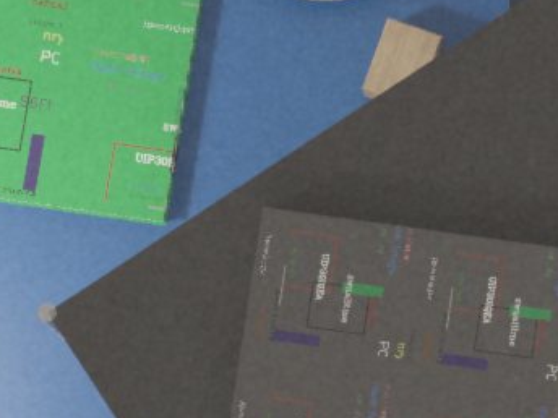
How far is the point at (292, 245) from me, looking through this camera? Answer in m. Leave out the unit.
1.85
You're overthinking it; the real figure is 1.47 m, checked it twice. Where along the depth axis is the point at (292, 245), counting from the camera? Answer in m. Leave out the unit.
1.47
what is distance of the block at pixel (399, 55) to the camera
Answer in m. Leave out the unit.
1.9
